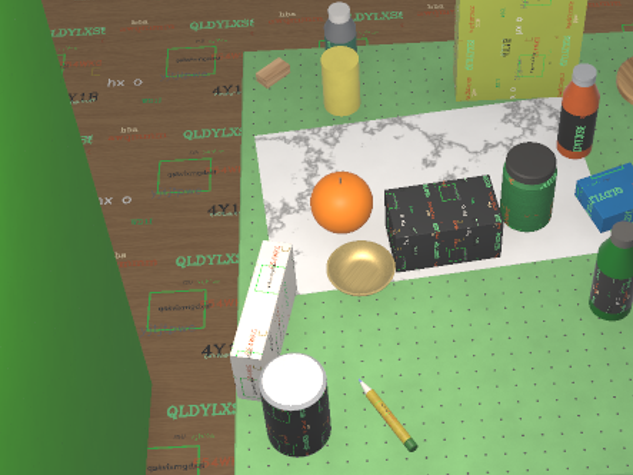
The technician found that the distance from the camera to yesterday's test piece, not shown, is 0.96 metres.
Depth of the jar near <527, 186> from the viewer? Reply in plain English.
It's about 1.58 metres away.
